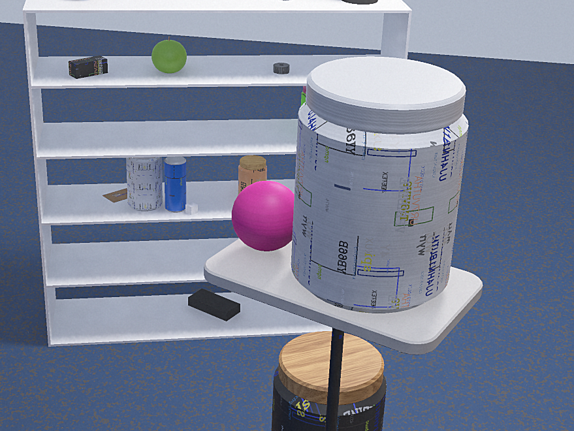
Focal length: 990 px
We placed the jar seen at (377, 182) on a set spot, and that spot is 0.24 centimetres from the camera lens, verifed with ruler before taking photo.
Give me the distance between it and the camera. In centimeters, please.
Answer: Roughly 47 centimetres. The 0.24 centimetres figure must have the wrong number or unit.
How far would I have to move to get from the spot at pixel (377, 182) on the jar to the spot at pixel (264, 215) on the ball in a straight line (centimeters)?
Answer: 9 centimetres
